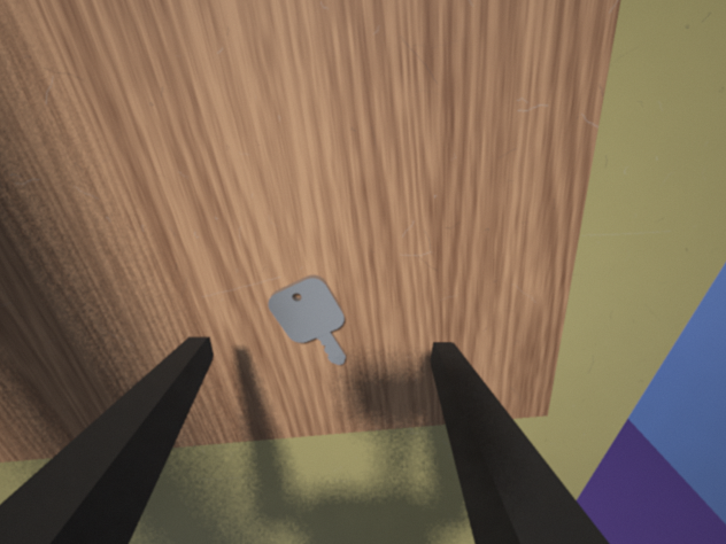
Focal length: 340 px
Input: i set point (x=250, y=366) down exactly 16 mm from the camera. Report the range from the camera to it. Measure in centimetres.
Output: I think there's been a mix-up: it looks like 15.8 cm, not 16 mm.
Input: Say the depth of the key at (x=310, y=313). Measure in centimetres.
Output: Somewhere near 14.3 cm.
